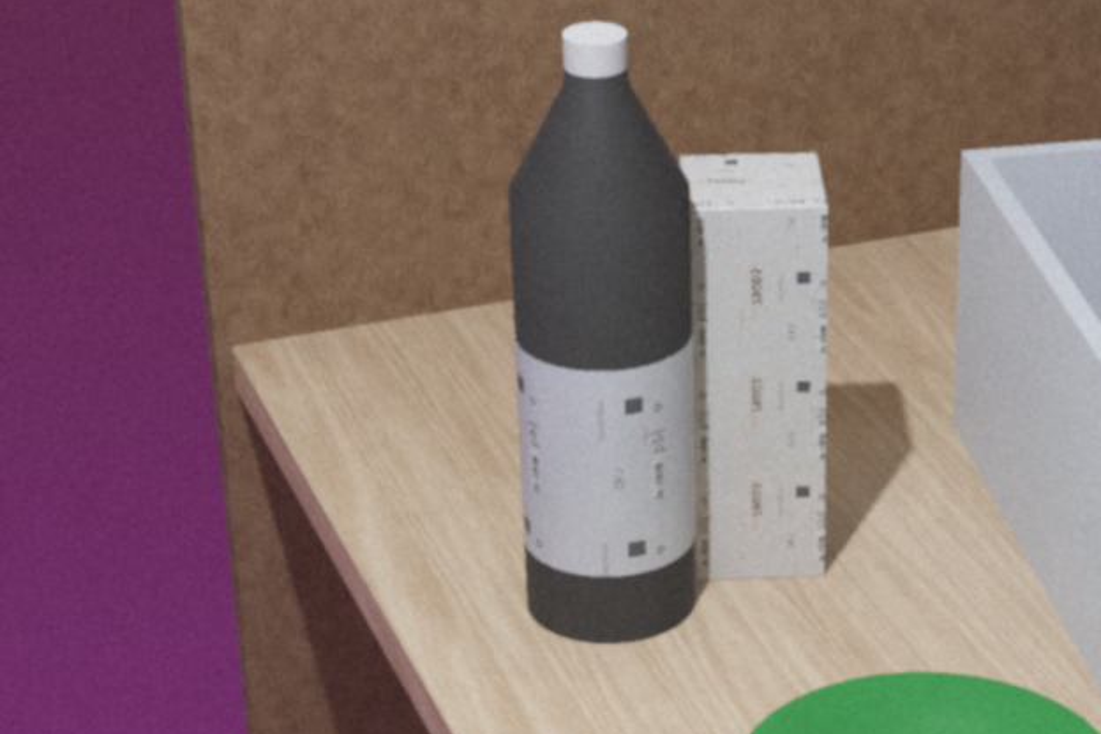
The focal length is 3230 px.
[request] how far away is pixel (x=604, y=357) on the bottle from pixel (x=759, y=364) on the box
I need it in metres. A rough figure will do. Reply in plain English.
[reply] Around 0.1 m, point to point.
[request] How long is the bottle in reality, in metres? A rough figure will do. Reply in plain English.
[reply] It's 0.3 m long.
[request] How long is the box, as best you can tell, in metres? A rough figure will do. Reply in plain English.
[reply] I'd say 0.2 m.
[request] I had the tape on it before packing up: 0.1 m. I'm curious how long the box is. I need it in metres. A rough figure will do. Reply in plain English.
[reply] From what you told me, 0.1 m.
